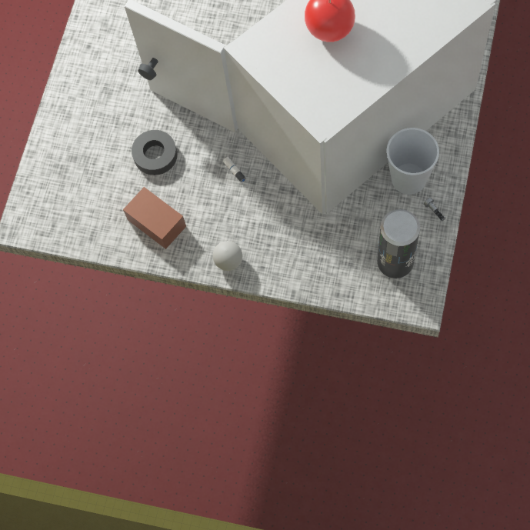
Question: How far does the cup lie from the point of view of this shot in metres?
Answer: Approximately 1.63 m

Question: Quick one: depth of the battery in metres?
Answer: Approximately 1.63 m

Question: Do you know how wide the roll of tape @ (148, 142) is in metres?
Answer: Approximately 0.06 m

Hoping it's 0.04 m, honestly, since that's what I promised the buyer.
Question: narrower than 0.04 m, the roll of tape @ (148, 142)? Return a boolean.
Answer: False

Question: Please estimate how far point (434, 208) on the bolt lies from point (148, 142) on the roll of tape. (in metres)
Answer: Approximately 0.44 m

